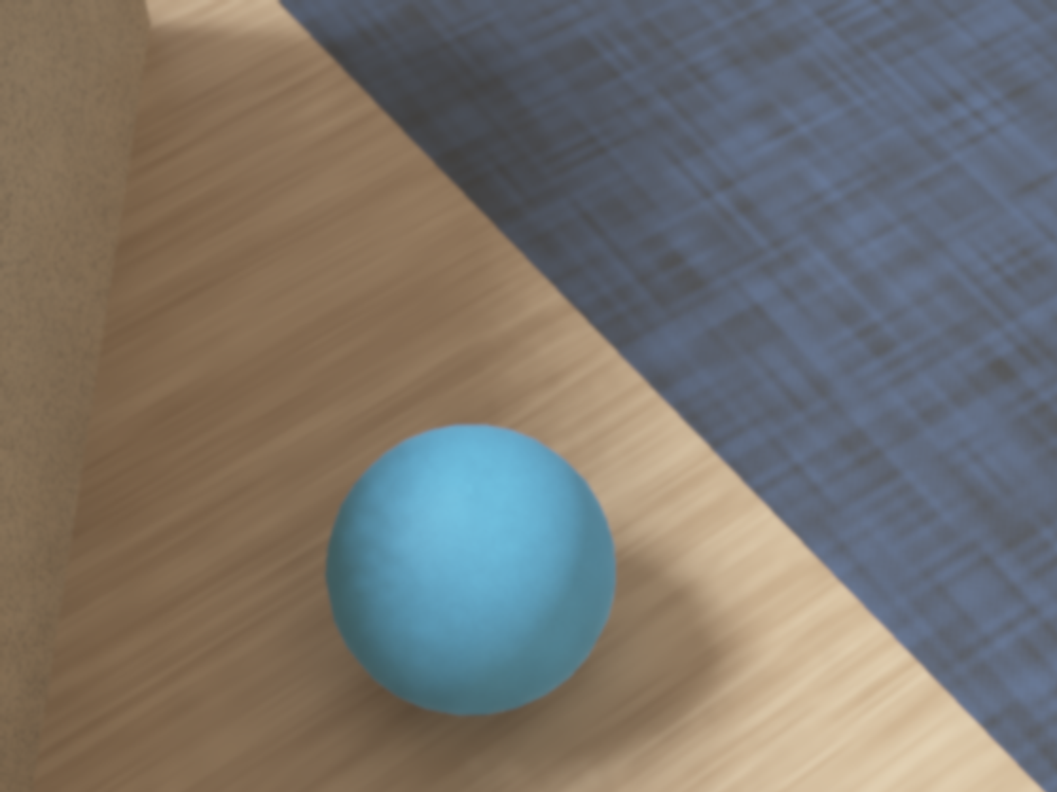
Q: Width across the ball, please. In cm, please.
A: 5.5 centimeters.
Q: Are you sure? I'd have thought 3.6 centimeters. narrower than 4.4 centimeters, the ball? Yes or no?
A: No.
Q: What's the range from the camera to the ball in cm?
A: 37.7 centimeters.
